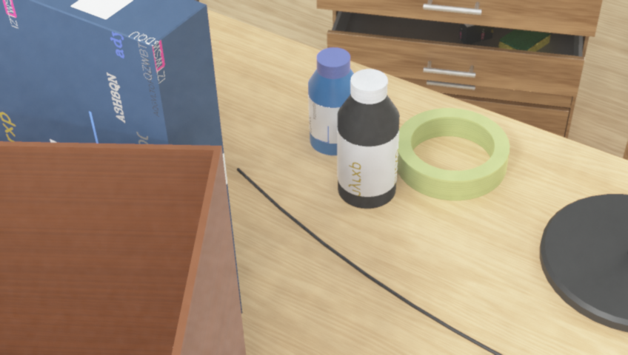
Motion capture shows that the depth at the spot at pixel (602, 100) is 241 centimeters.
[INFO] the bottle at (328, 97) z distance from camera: 83 centimeters
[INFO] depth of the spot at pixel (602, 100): 241 centimeters
